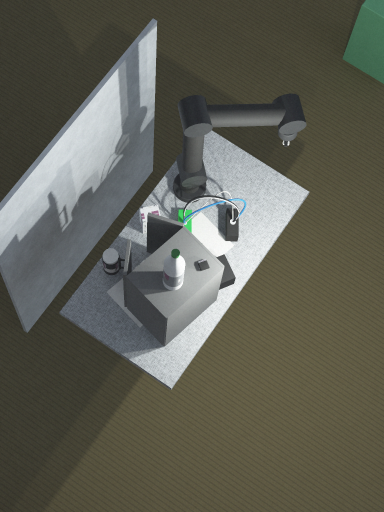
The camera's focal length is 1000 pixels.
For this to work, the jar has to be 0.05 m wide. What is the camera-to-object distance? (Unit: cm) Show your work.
True span ≈ 6.0 cm
Edge pixels: (102, 262), (117, 261)
Span in the image = sqrt((117 - 102)^2 + (262 - 261)^2) = 15 px
Depth = focal length * true span / span in the image = 1000 * 6.0 / 15 = 400.0 cm
